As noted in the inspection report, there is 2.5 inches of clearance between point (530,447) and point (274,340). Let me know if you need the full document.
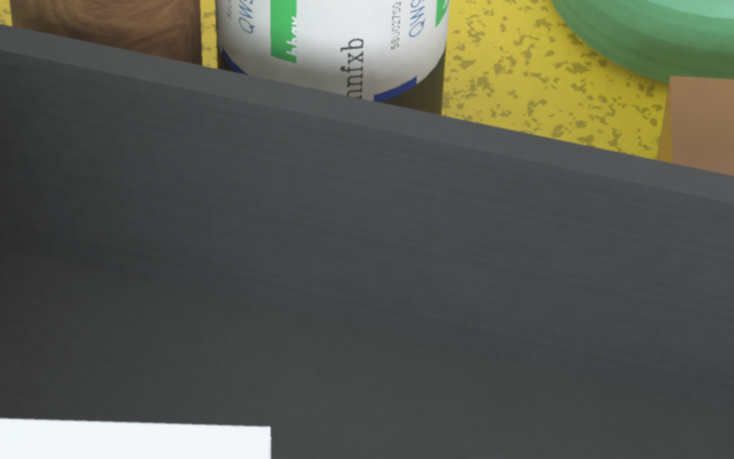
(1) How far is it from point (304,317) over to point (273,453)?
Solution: about 1.6 inches
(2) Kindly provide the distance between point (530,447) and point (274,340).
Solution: 2.5 inches
